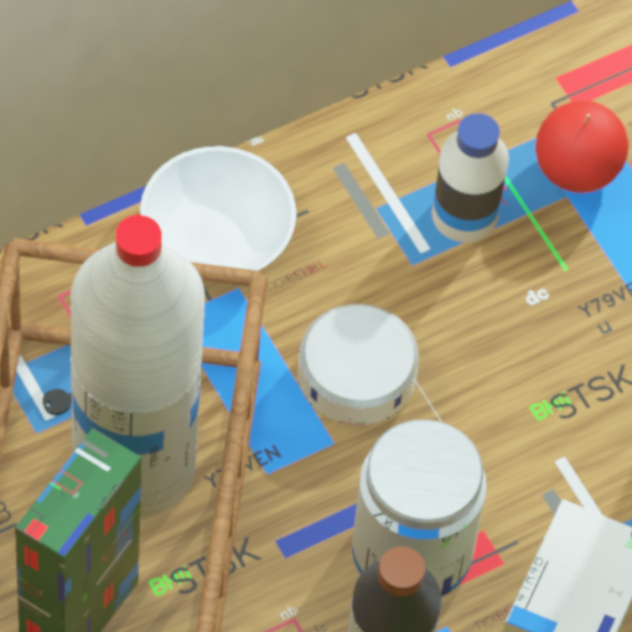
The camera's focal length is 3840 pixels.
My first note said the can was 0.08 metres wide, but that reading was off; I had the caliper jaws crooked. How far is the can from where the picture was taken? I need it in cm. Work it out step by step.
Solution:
Real size ≈ 8.4 cm
Endpoints: (299, 357), (417, 372)
Size in the image = √((417 − 299)² + (372 − 357)²) = 119 px
Depth = focal length × real size ÷ size in the image = 3840 × 8.4 ÷ 119 = 271.1 cm
